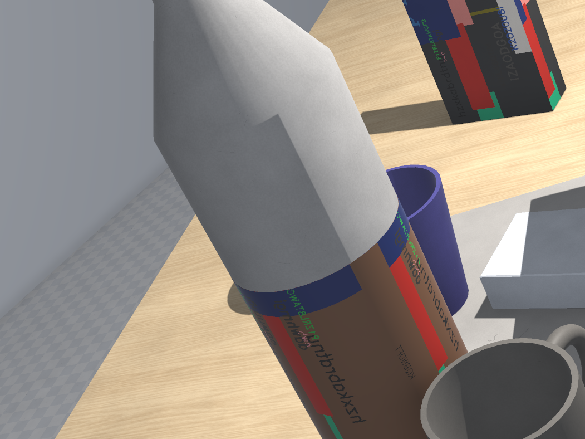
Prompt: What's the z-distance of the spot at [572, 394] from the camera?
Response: About 433 mm from the camera.

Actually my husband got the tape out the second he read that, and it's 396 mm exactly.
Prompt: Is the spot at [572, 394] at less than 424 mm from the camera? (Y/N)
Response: Y

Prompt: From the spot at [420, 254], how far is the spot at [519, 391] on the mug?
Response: It comes to 75 mm.

